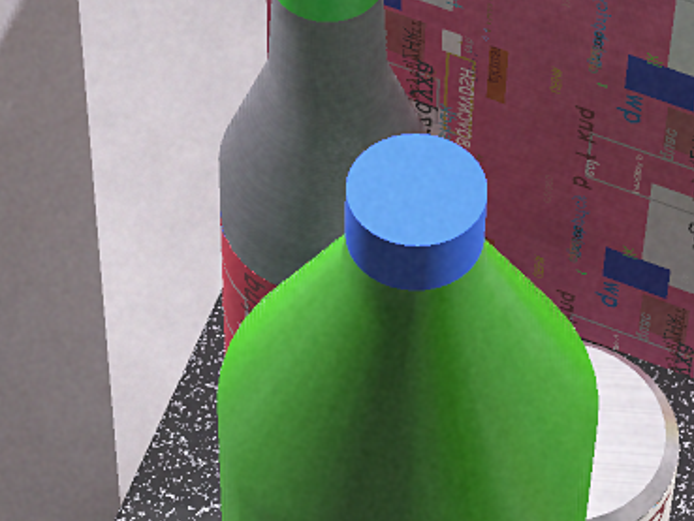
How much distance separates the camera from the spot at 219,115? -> 76.7 in.
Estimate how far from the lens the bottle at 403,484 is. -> 29.6 in.
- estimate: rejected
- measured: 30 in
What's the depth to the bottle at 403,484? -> 30 in.
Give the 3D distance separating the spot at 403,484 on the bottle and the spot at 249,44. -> 49.6 in.
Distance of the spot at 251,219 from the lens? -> 37.3 in.
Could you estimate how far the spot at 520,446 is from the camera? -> 30.2 in.
